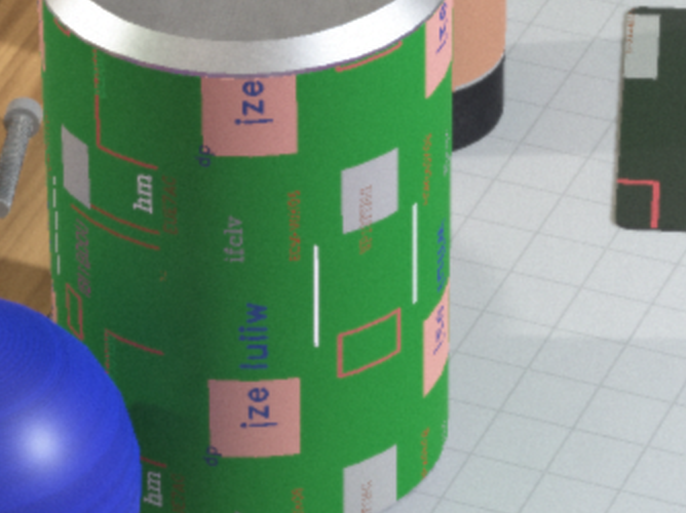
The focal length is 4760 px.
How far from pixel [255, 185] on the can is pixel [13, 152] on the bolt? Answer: 158 millimeters
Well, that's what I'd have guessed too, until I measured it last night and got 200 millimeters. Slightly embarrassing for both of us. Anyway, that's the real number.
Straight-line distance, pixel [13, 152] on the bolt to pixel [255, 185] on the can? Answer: 200 millimeters
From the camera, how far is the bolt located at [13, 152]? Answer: 1237 millimeters
